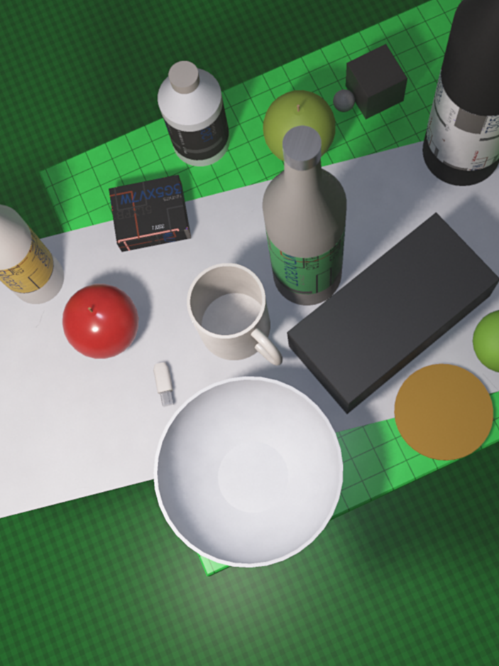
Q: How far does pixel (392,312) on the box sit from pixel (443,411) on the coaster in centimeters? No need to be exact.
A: 12 cm
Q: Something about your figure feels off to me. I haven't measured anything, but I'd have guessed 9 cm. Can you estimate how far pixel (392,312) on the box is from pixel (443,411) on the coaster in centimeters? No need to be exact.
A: 12 cm
